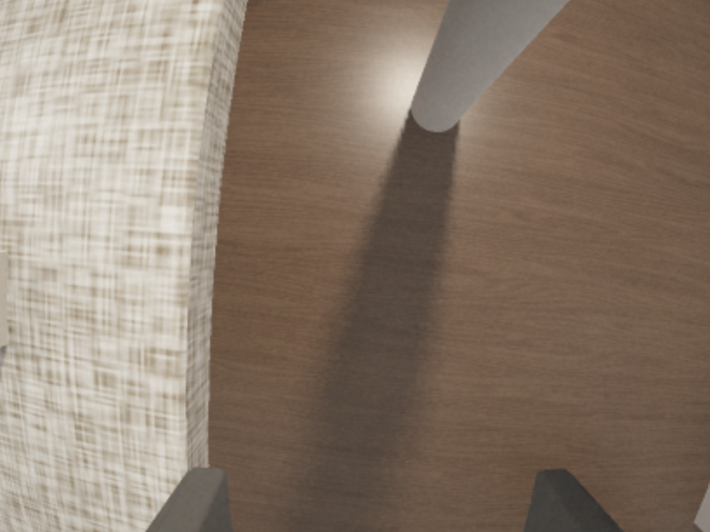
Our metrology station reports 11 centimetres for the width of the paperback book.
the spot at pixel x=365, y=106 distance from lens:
81.3 centimetres
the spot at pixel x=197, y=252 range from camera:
15.2 centimetres
